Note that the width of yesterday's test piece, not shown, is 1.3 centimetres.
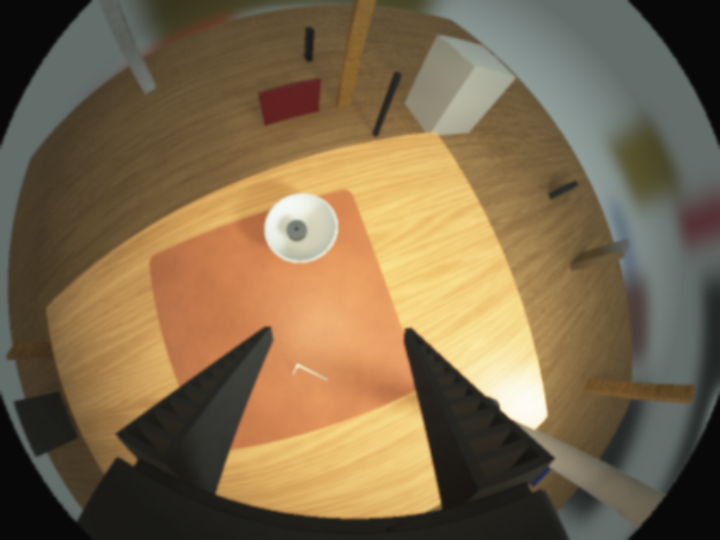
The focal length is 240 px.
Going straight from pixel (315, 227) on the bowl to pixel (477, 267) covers 34.1 centimetres.
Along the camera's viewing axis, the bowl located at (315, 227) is 40.9 centimetres out.
